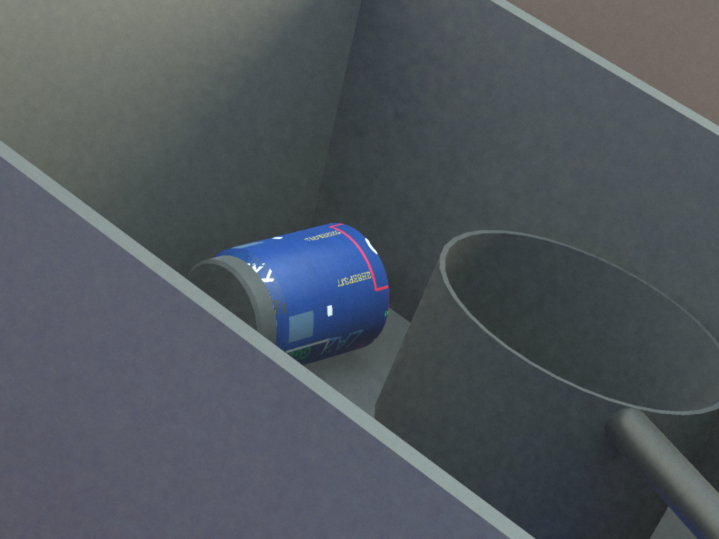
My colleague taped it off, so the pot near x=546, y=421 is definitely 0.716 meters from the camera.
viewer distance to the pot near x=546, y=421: 0.716 meters
